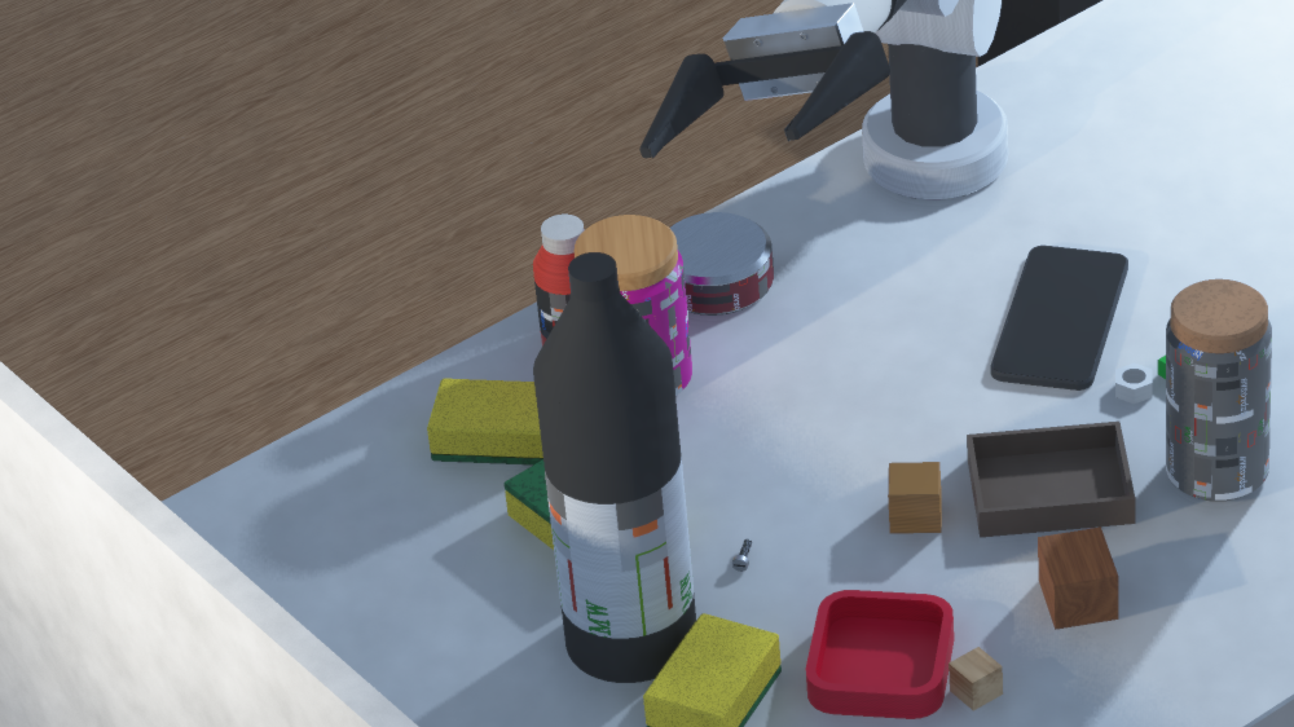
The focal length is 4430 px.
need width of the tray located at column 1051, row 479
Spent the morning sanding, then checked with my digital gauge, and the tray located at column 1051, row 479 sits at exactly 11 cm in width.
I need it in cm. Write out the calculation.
Actual size ≈ 11.0 cm (from the question)
There's nothing to calculate: the width is 11.0 cm.
